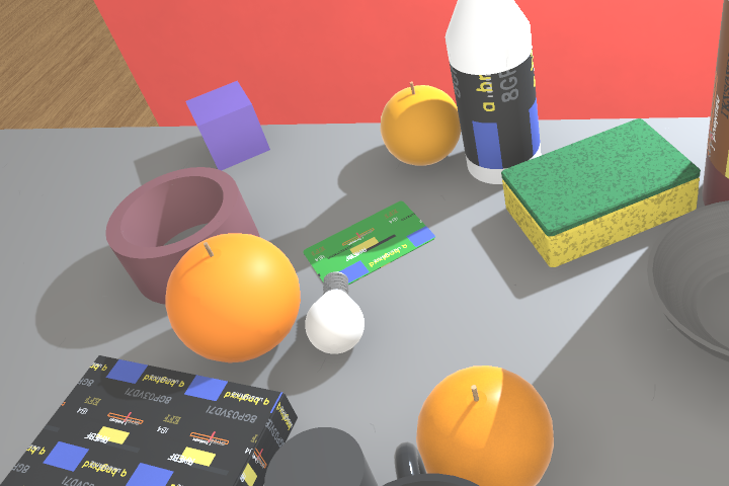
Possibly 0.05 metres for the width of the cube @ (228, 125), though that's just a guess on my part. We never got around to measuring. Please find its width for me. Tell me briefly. The physical width of the cube @ (228, 125) comes out to 0.048 metres.
